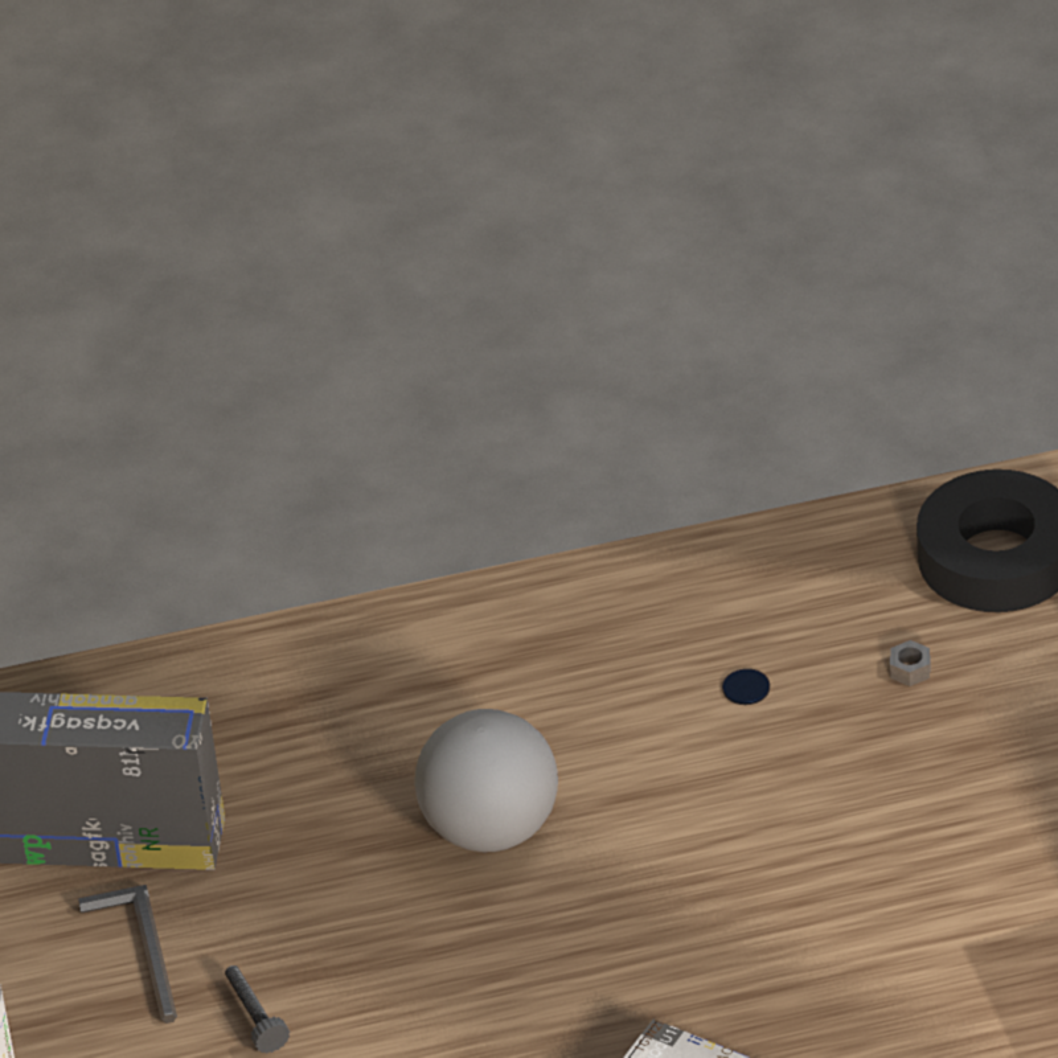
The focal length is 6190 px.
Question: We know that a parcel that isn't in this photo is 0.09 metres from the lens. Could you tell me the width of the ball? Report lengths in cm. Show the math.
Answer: Depth ≈ 244.0 cm
Edge pixels: (415, 780), (557, 780)
Size in the image = 557 − 415 = 142 px
True size = depth × size in the image ÷ focal length = 244.0 × 142 ÷ 6190 = 5.6 cm
